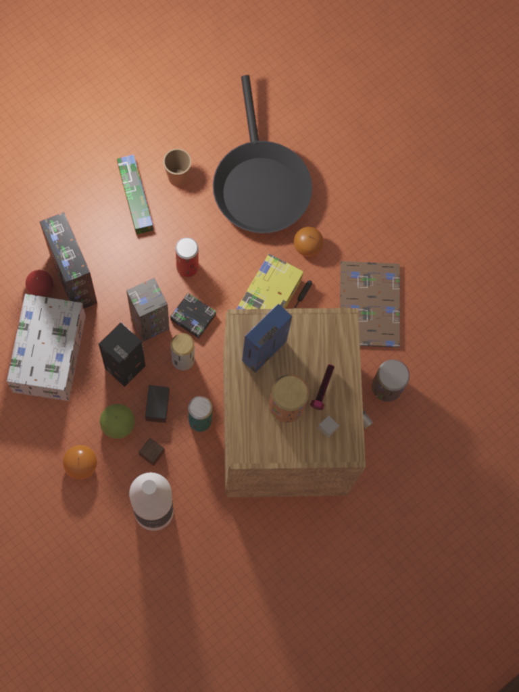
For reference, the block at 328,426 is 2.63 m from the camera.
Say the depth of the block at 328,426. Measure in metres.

2.63 m.

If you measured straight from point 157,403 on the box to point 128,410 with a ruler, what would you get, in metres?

~0.07 m.

